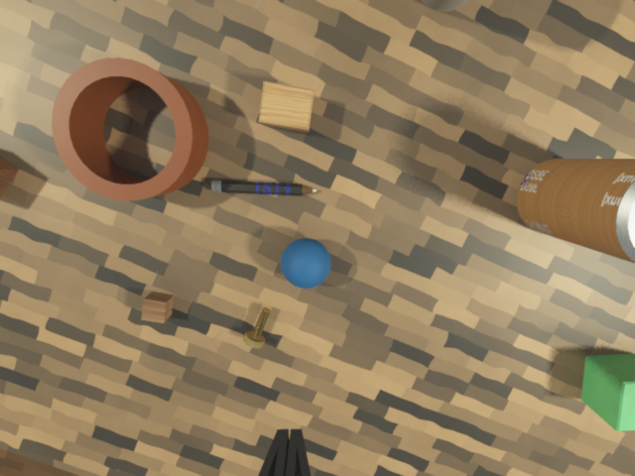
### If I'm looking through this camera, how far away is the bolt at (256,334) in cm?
35.4cm

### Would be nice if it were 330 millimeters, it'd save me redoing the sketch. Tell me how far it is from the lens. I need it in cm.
35.4cm

